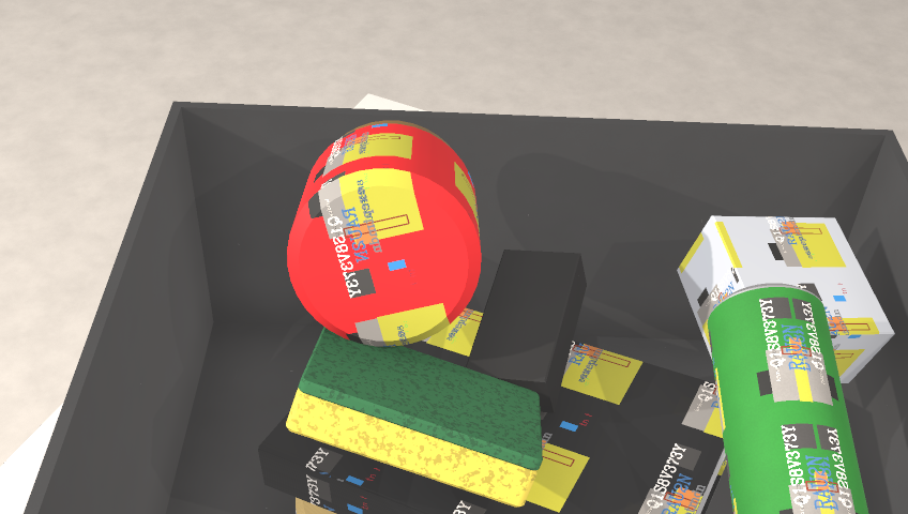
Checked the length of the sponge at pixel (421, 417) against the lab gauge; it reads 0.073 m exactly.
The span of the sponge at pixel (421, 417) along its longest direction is 0.073 m.
